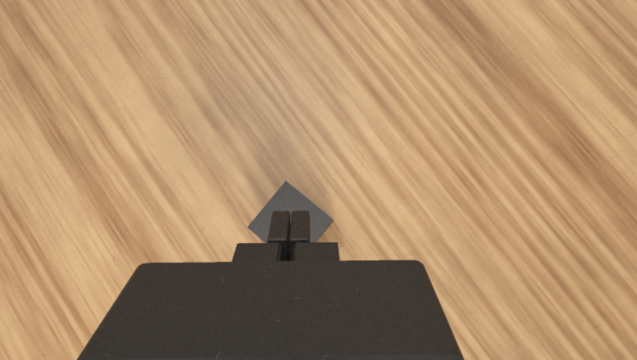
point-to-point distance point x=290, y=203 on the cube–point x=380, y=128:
0.083 m
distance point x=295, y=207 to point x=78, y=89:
0.185 m
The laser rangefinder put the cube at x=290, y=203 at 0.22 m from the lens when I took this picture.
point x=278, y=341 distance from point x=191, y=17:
0.256 m
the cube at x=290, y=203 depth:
0.22 m
